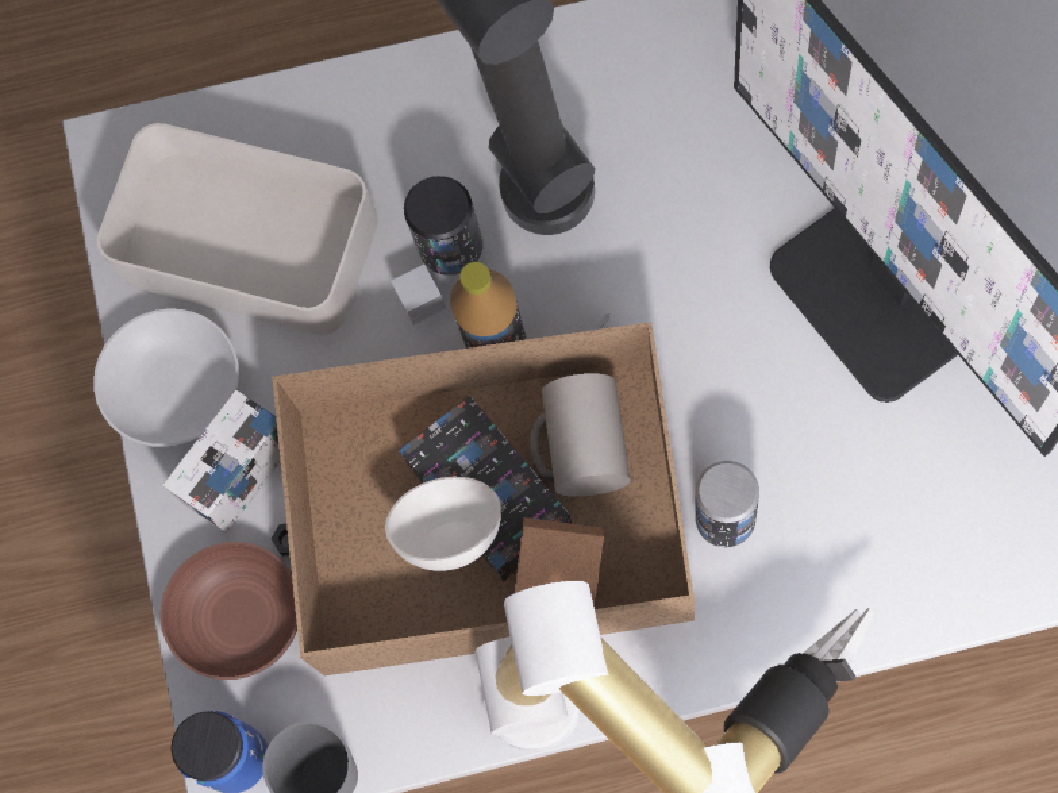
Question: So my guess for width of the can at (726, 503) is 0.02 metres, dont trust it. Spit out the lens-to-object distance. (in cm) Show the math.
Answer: Actual size ≈ 6.2 cm
Edges: (696, 503), (757, 503)
Size in the image = 757 - 696 = 61 px
Focal length ≈ 1790 px
Distance from the camera = focal length × actual size / size in the image = 1790 × 6.2 / 61 = 181.9 cm
